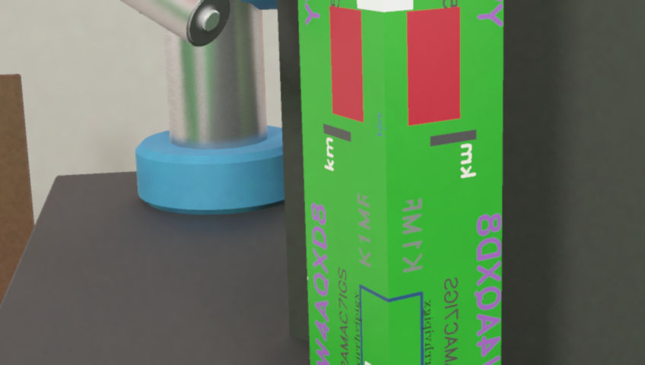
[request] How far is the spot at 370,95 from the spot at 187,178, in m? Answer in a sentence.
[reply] It comes to 0.383 m.
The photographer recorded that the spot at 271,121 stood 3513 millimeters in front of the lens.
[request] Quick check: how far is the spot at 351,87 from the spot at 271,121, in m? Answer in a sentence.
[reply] I get 3.194 m.
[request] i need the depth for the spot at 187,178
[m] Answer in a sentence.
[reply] The camera is 0.691 m from the spot at 187,178.
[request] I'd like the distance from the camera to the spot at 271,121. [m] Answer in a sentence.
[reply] It's 3.513 m.
